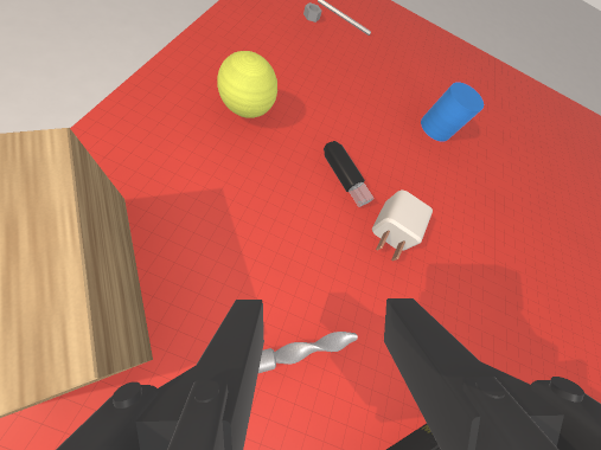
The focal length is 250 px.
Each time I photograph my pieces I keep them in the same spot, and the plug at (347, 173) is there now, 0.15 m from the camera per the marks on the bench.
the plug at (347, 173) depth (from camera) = 0.15 m
